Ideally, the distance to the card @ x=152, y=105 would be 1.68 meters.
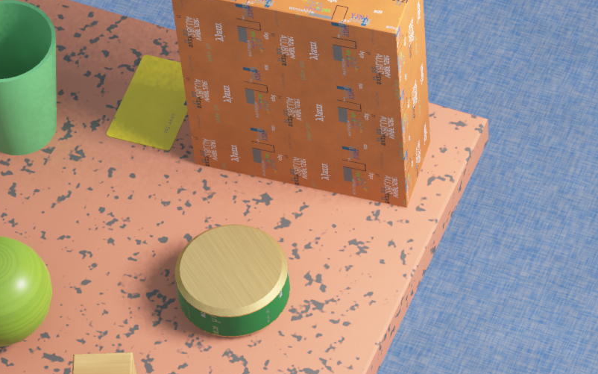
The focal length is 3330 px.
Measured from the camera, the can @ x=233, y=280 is 2.49 meters away.
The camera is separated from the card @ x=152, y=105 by 2.64 meters.
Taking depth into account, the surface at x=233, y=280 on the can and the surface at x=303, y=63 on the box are 0.17 meters apart.
